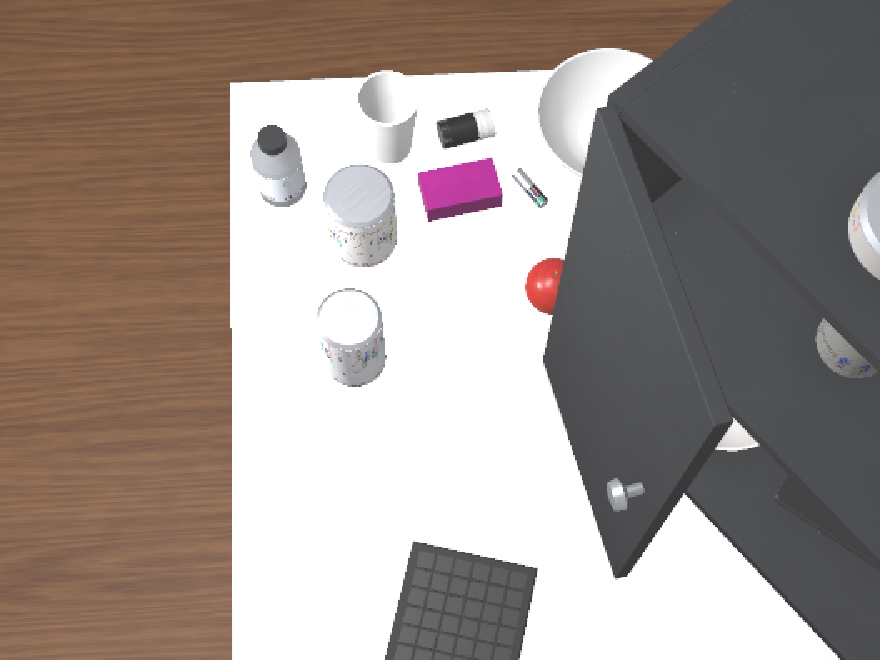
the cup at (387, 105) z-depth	1.52 m
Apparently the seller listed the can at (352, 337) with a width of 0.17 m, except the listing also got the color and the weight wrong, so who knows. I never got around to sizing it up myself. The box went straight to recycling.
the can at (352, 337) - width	0.06 m
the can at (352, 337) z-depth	1.34 m
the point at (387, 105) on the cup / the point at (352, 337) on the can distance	0.32 m
